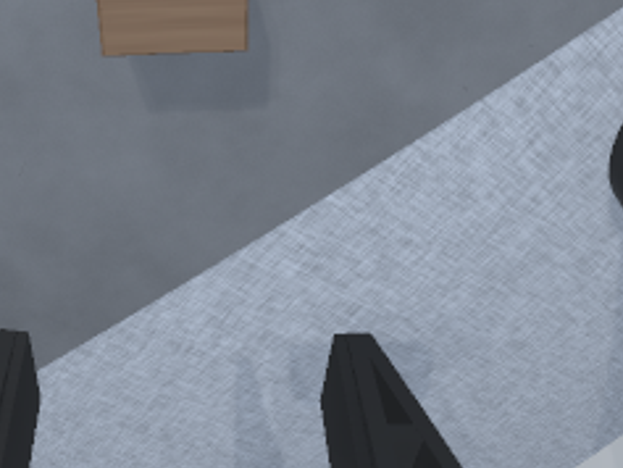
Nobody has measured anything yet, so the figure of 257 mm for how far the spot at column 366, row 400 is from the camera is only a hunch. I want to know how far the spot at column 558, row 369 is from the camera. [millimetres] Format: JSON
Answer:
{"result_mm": 450}
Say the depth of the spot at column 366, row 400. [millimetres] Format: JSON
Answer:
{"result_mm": 105}
